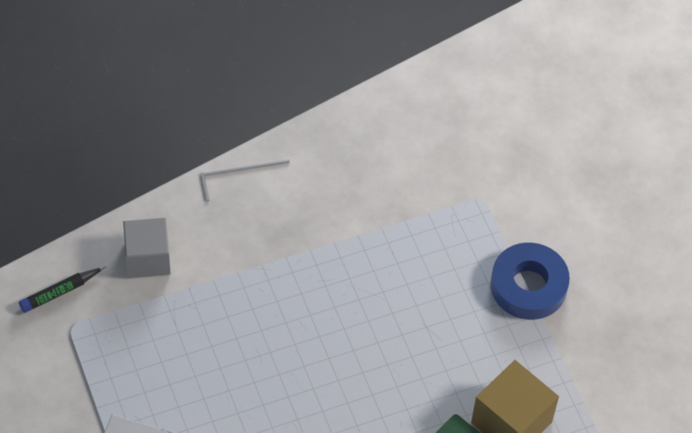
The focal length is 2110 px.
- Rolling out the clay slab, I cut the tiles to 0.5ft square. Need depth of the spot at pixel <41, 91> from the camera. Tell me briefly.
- The depth at the spot at pixel <41, 91> is 10ft.
